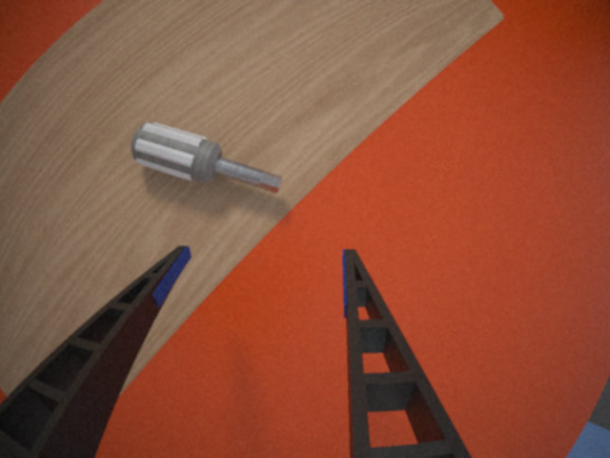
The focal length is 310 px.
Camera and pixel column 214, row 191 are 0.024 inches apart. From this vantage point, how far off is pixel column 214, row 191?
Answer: I think there's been a mix-up: it looks like 6.1 inches, not 0.024 inches.
